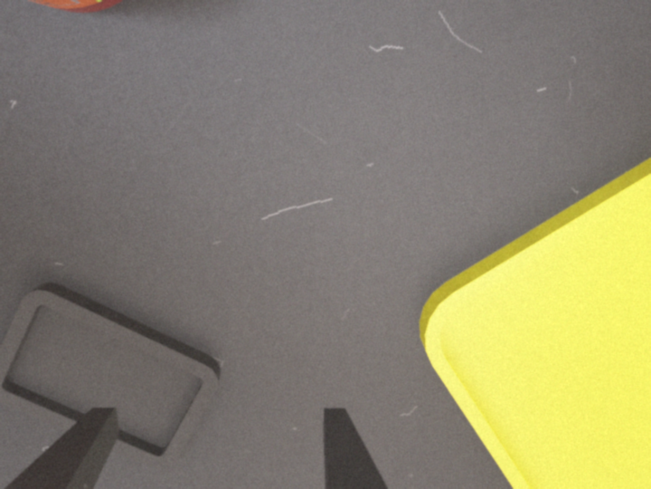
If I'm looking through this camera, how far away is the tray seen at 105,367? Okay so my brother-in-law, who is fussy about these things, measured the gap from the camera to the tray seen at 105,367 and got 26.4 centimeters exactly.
26.4 centimeters.
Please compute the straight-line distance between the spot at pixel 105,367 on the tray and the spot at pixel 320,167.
About 13.7 centimeters.
